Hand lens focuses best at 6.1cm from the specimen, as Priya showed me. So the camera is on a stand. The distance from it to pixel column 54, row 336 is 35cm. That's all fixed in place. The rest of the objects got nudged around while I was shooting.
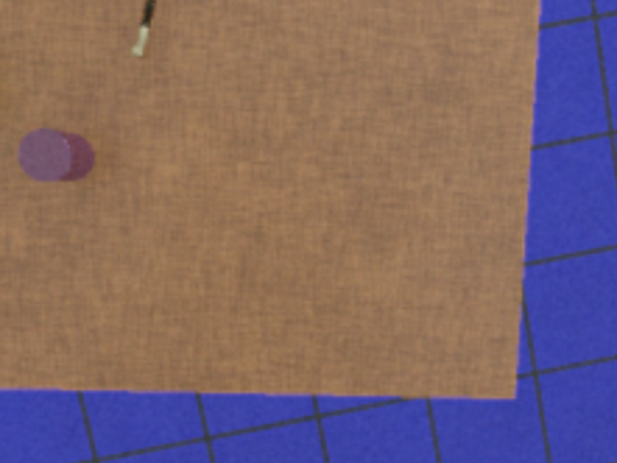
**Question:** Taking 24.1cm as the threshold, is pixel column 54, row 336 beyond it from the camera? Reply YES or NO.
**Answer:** YES

